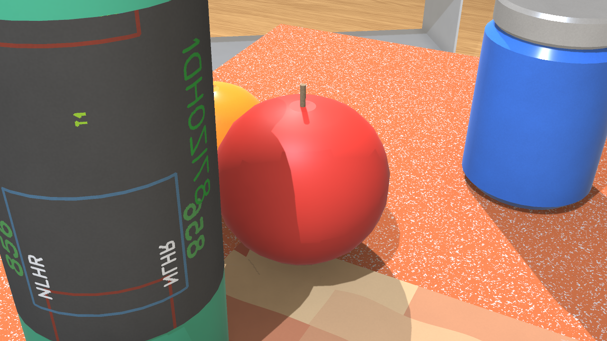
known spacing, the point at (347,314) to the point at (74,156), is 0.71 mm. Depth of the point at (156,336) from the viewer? about 216 mm
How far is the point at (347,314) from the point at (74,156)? It looks closer to 151 mm, so I'd double-check that 0.71 mm.
